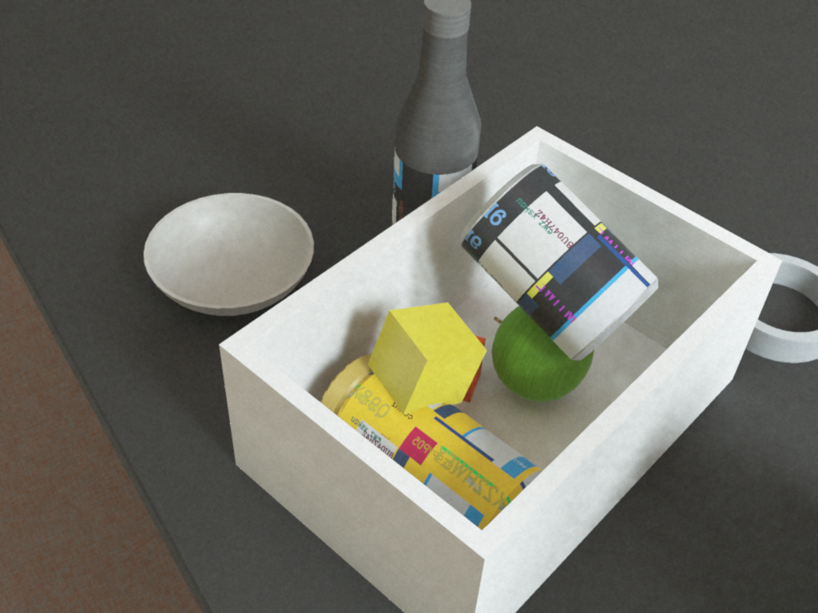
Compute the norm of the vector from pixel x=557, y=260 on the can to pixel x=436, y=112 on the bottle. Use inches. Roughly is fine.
6 inches
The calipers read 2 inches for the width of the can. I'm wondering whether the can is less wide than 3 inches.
Yes
